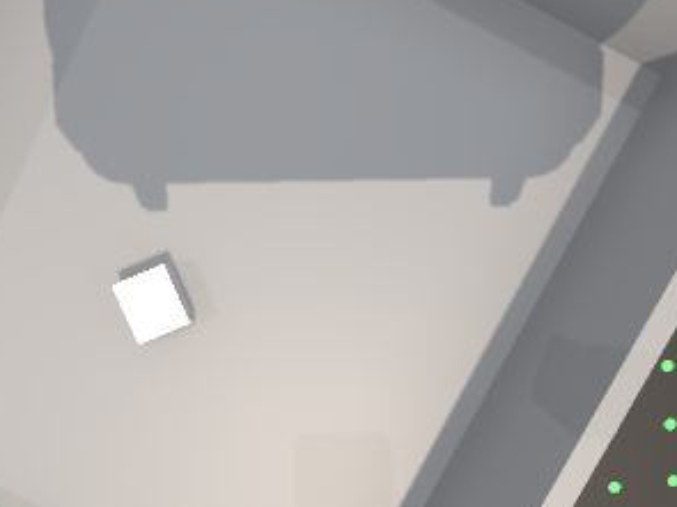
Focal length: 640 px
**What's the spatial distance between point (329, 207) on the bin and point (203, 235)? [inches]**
2 in

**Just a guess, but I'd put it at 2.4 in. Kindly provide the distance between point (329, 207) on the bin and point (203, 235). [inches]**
2 in

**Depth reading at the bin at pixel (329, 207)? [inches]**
9.9 in

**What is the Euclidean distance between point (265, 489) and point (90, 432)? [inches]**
2.9 in

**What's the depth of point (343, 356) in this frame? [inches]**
9.9 in

